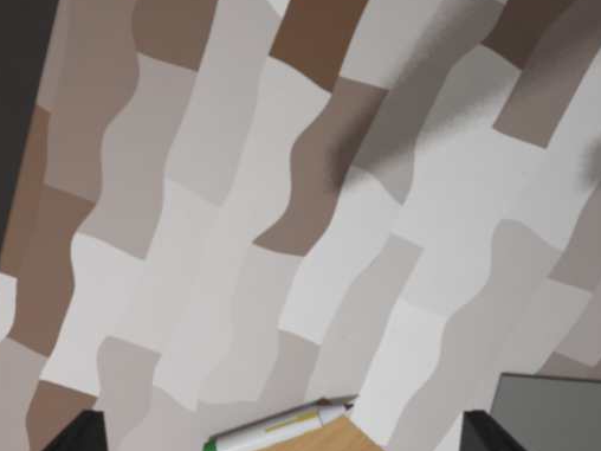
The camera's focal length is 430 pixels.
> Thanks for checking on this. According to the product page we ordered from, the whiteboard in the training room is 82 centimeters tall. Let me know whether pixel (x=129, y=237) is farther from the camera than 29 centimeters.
No.
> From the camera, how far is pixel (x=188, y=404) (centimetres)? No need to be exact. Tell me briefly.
In camera coordinates, pixel (x=188, y=404) has a depth of 23 centimeters.
